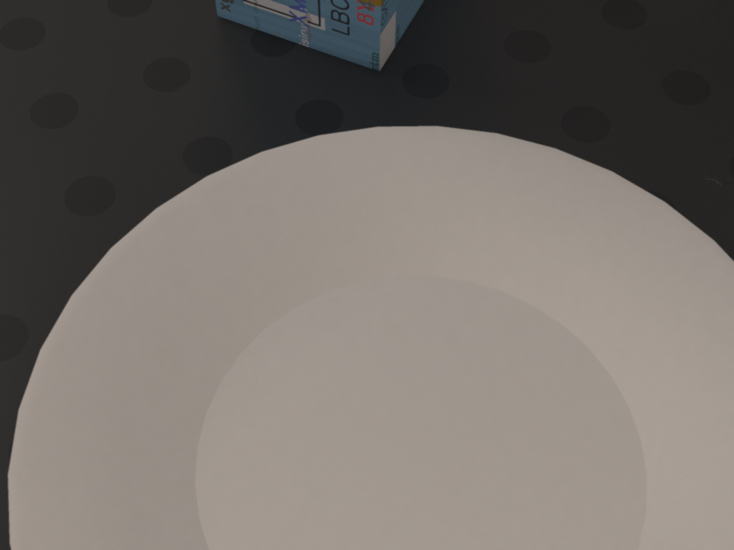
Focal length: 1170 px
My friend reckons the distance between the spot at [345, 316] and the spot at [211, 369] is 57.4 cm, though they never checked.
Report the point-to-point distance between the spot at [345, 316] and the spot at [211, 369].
Roughly 4.3 cm
